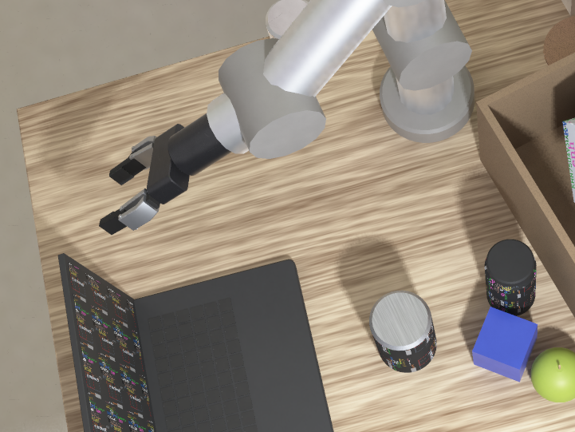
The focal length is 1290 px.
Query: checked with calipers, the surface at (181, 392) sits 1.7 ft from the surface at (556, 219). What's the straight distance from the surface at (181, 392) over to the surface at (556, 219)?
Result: It comes to 1.7 ft.
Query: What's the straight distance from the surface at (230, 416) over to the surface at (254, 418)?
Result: Straight line: 0.1 ft.
